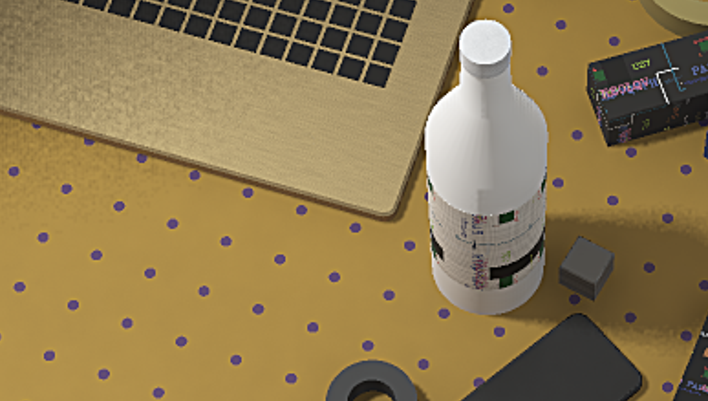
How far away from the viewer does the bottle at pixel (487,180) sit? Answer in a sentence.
I'd estimate 173 cm.
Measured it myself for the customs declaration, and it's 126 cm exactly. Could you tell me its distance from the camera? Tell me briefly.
Depth: 126 cm.
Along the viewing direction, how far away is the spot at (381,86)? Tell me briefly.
143 cm.
